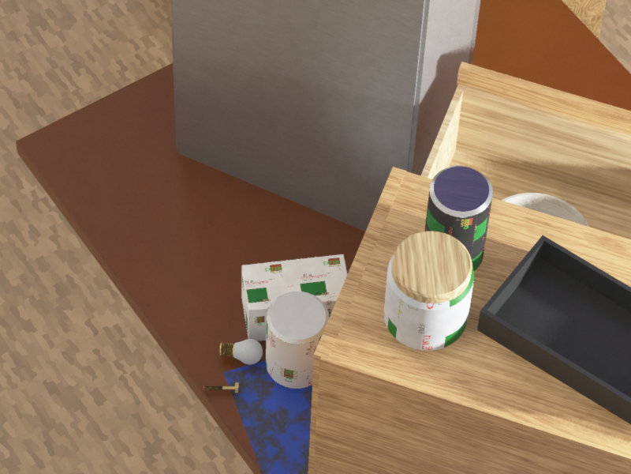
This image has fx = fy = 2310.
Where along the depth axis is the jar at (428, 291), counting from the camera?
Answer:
~235 centimeters
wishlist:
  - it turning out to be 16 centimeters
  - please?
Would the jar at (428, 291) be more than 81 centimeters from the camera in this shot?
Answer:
yes
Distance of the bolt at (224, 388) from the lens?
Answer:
~278 centimeters
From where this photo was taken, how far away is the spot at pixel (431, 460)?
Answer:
~251 centimeters
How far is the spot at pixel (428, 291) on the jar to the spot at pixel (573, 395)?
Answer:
~20 centimeters
